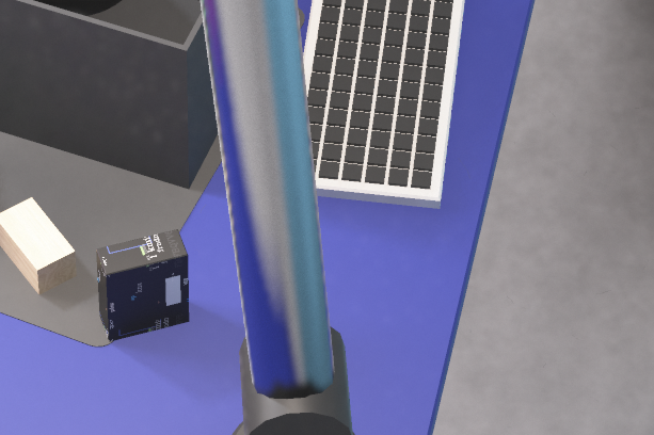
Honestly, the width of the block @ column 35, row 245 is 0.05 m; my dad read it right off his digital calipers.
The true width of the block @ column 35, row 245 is 0.05 m.
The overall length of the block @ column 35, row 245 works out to 0.09 m.
